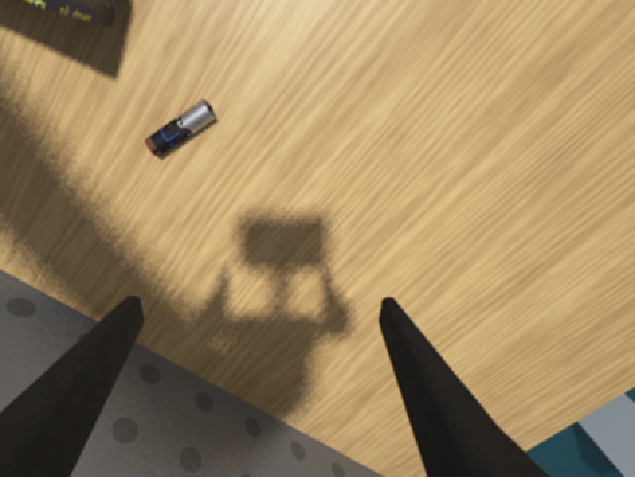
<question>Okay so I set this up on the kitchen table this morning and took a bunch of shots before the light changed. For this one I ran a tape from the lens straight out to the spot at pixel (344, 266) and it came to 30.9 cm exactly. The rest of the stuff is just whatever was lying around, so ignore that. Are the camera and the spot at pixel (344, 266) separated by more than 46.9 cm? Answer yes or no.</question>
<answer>No</answer>
